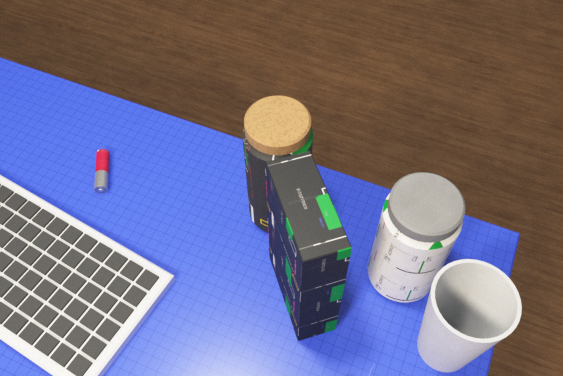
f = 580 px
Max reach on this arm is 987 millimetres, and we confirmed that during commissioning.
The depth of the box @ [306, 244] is 406 millimetres.
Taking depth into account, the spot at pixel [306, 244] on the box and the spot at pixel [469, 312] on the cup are 191 millimetres apart.
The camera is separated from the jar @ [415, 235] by 452 millimetres.
